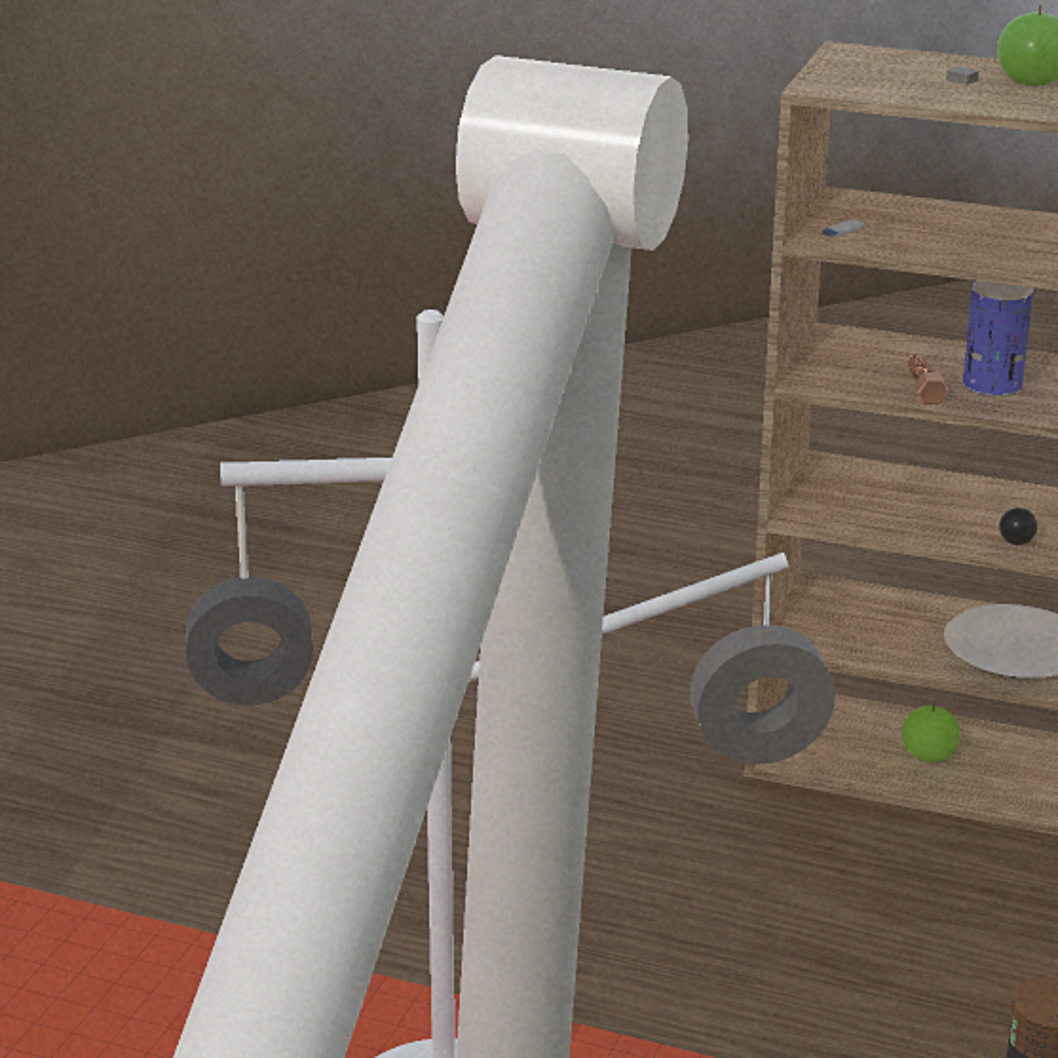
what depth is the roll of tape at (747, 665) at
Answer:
1.151 meters
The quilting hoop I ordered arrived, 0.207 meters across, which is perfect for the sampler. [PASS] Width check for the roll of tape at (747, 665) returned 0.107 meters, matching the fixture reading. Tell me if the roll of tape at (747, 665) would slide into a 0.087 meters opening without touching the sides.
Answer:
no
